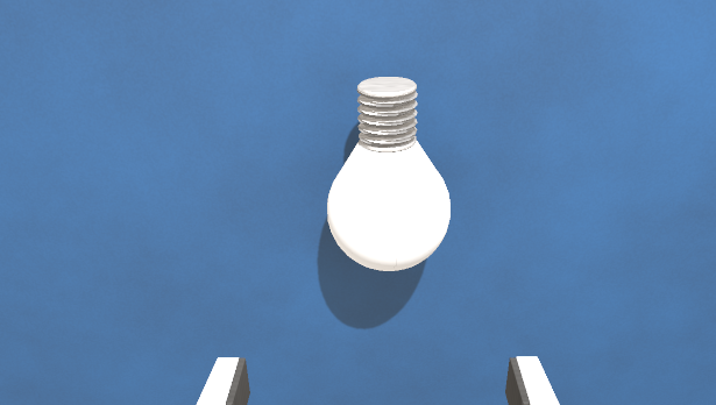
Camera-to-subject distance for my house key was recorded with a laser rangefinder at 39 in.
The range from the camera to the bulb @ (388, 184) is 6.6 in.
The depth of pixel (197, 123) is 7.6 in.
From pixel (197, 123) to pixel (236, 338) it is 3.4 in.
